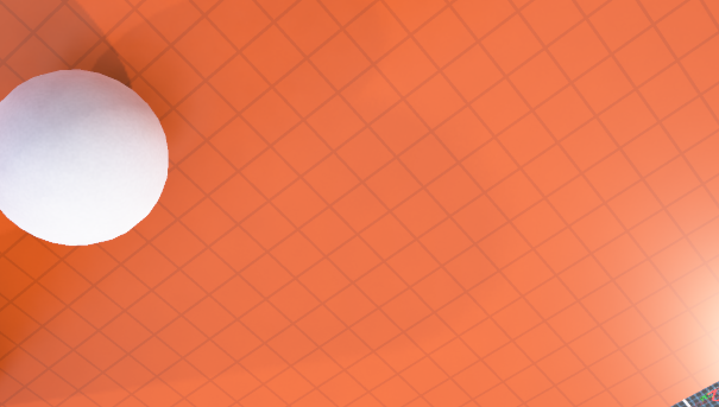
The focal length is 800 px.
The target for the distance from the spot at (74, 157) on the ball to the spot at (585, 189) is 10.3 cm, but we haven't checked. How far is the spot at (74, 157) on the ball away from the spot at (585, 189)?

That's roughly 12.5 cm.

